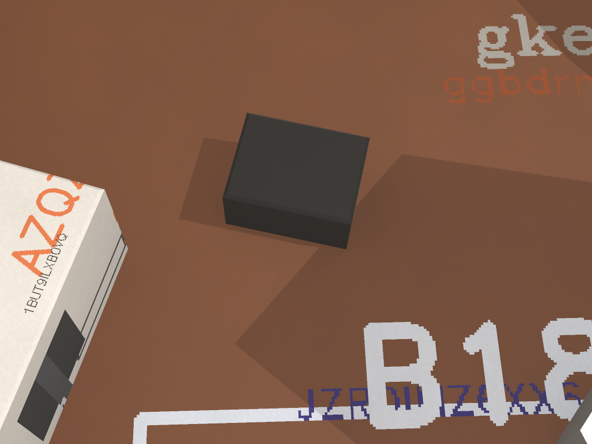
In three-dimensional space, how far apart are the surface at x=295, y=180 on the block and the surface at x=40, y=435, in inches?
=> 4
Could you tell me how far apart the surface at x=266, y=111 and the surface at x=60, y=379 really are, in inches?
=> 4
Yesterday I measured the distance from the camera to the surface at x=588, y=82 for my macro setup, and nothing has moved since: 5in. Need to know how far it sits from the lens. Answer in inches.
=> 5
